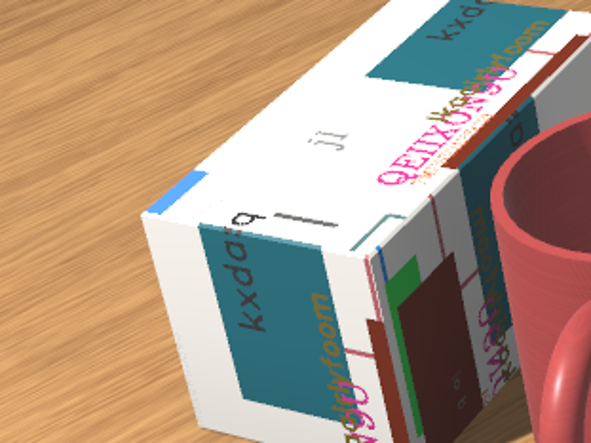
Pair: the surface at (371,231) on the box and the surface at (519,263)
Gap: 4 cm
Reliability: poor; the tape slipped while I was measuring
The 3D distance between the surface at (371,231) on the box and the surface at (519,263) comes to 5 cm.
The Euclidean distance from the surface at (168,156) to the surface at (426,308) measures 20 cm.
